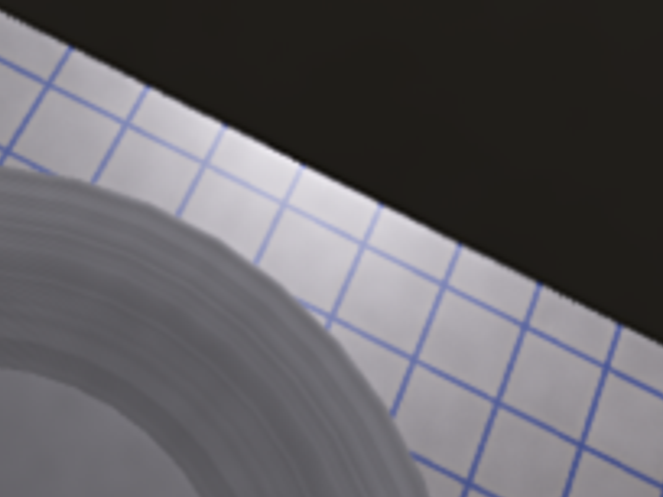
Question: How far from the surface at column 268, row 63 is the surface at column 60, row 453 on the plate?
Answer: 634 mm.

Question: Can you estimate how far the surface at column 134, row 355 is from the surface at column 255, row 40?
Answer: 601 mm.

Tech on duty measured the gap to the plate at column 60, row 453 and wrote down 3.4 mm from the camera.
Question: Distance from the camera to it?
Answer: About 399 mm, going by the photo. Is 3.4 mm a typo?

